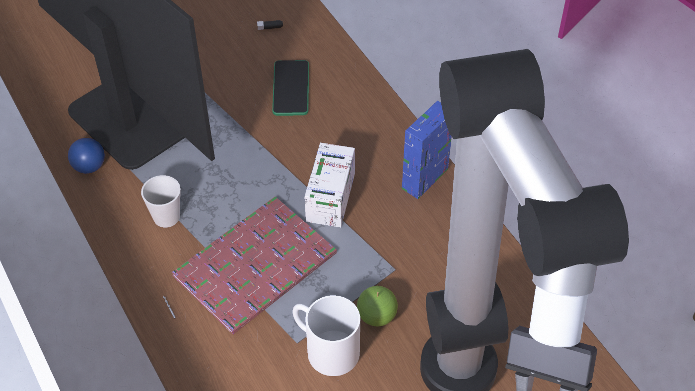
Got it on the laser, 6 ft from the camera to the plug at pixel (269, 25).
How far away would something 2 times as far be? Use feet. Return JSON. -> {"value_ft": 12}
